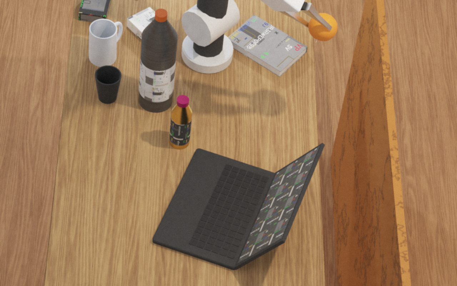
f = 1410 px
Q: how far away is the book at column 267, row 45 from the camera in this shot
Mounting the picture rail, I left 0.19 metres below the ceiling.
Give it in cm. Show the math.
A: Real span ≈ 18.3 cm
Edge pixels: (238, 28), (294, 62)
Apparent span = √((294 − 238)² + (62 − 28)²) = 66 px
Depth = focal length × real span ÷ apparent span = 1410 × 18.3 ÷ 66 = 391.0 cm
